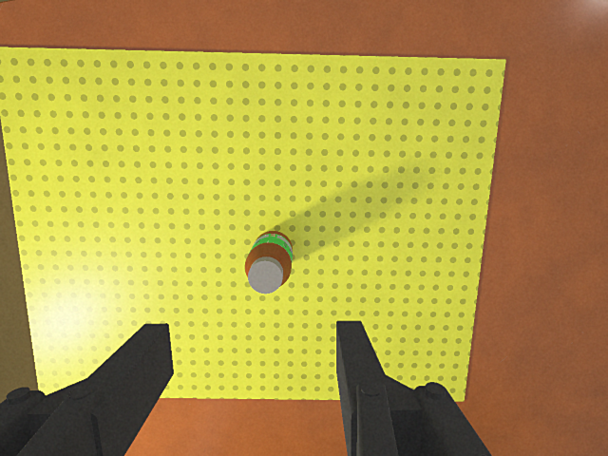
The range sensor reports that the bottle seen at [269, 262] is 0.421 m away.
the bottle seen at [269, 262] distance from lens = 0.421 m
